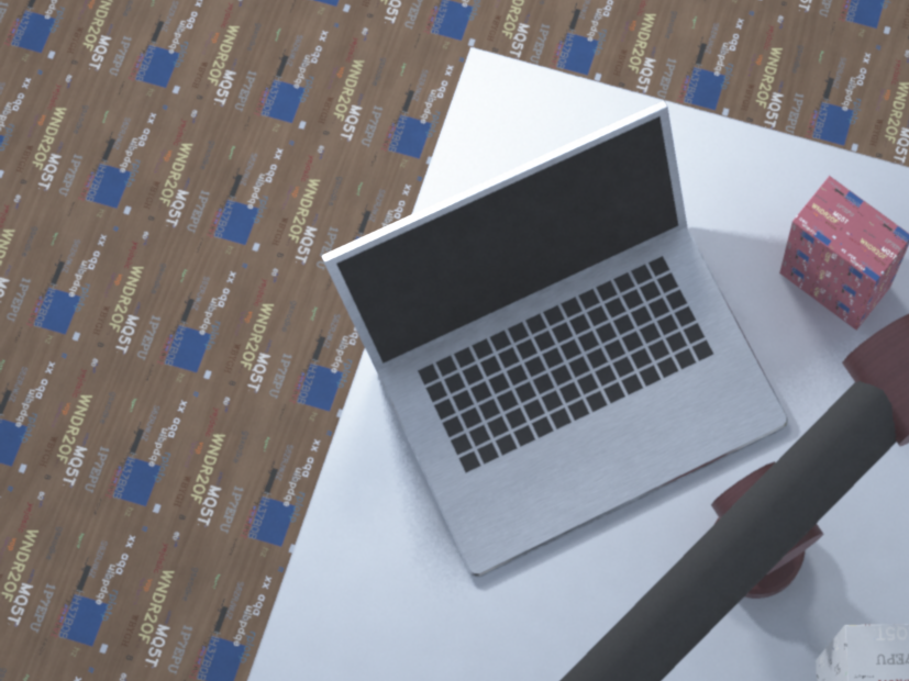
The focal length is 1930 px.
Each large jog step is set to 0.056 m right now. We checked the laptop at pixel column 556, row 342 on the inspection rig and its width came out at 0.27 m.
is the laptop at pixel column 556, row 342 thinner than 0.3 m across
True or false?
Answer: True.
